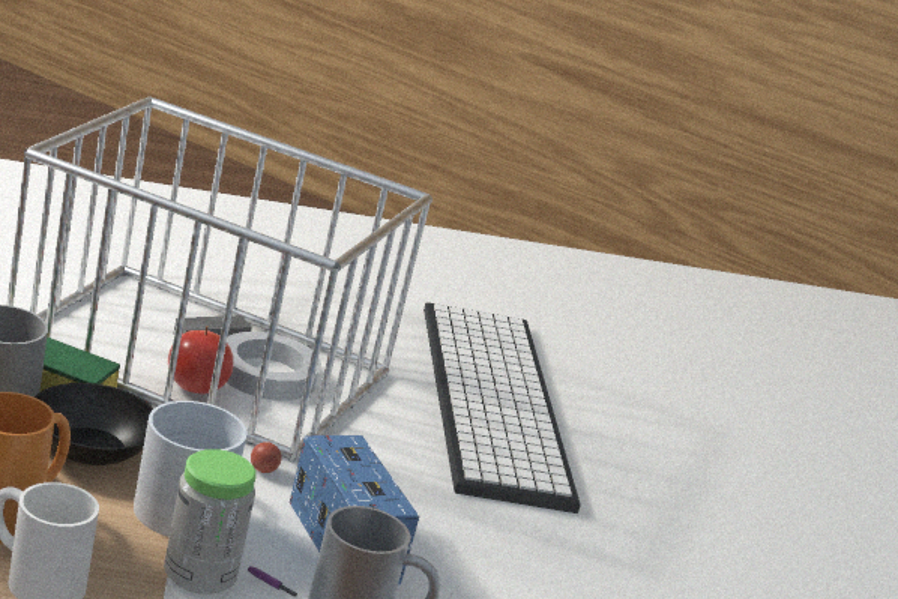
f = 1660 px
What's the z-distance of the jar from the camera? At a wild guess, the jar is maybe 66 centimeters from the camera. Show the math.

Real span ≈ 12.5 cm
Edge pixels: (196, 592), (224, 451)
Span in the image = √((224 - 196)² + (592 - 451)²) = 144 px
Depth = focal length × real span / span in the image = 1660 × 12.5 / 144 = 144.1 cm
